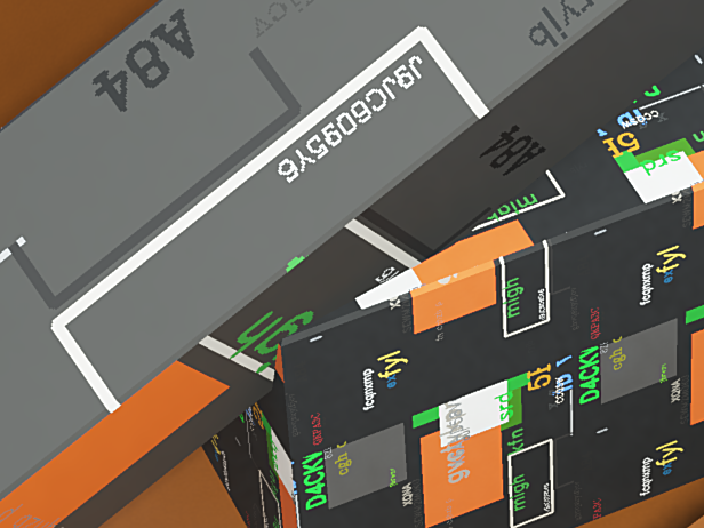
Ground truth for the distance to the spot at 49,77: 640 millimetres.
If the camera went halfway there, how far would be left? That would be 320 millimetres.
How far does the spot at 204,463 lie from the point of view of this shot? The depth is 608 millimetres.
